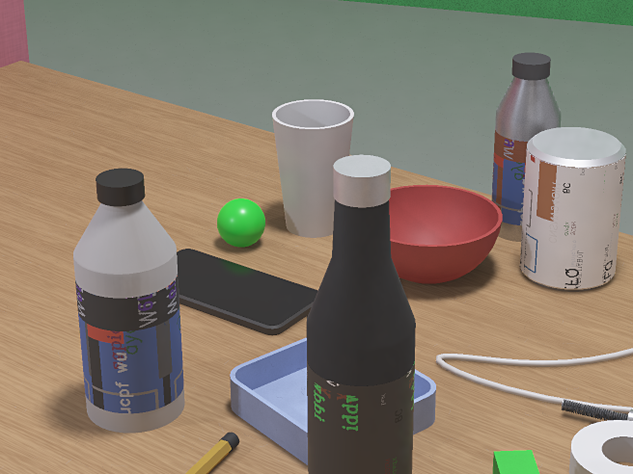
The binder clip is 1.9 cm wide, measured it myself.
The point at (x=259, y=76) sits 407.3 cm from the camera.
